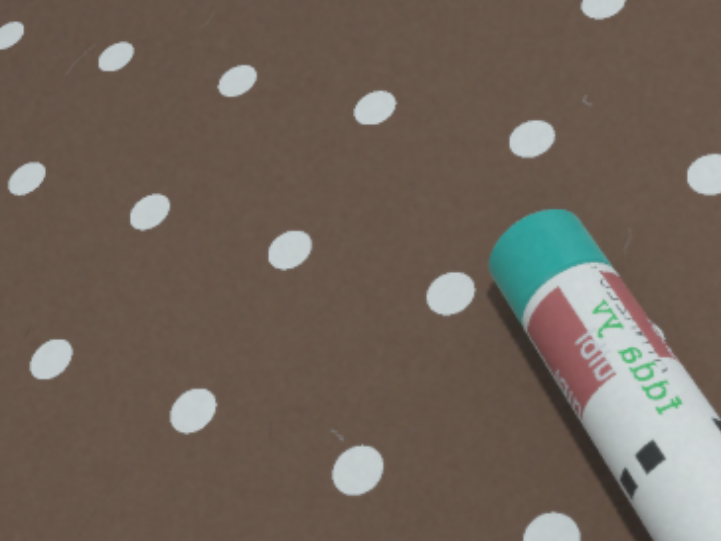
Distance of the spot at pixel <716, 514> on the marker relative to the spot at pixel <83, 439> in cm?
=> About 12.1 cm, straight-line.
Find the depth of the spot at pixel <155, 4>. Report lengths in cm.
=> Around 28.7 cm.
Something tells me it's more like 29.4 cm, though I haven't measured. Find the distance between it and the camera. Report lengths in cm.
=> Its depth is about 28.7 cm.
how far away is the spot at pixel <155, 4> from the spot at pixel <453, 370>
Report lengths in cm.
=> Around 13.6 cm, point to point.
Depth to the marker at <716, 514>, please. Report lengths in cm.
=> Depth: 15 cm.
